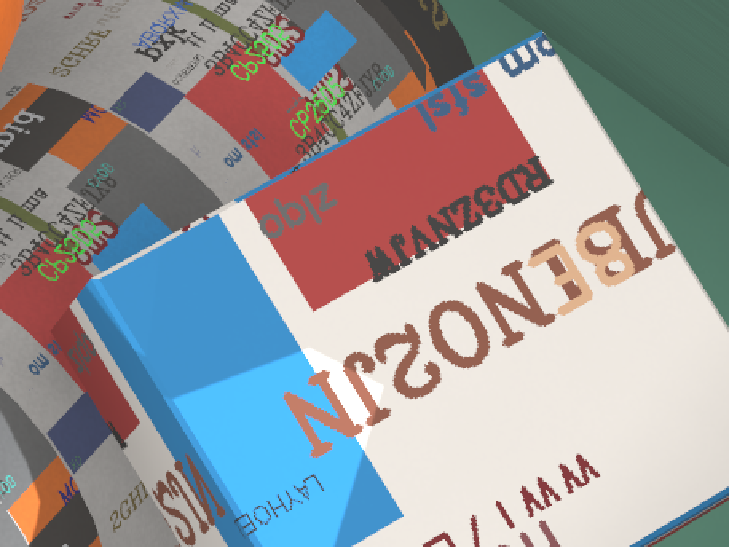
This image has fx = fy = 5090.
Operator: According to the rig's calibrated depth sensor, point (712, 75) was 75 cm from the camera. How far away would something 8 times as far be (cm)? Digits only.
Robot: 600
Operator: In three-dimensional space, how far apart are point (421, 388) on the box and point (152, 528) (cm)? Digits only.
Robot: 4.6
